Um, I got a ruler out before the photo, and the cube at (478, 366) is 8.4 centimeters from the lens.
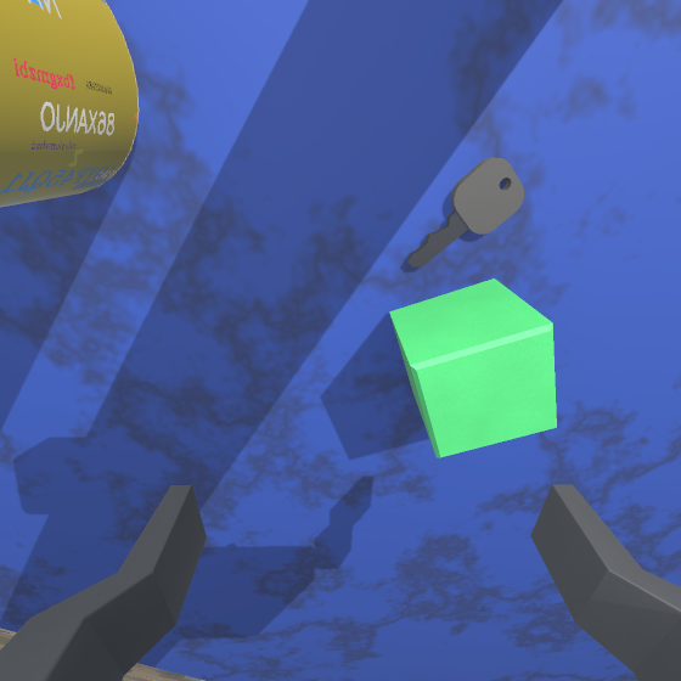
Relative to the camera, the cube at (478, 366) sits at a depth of 8.4 centimeters.
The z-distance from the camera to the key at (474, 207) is 9.6 centimeters.
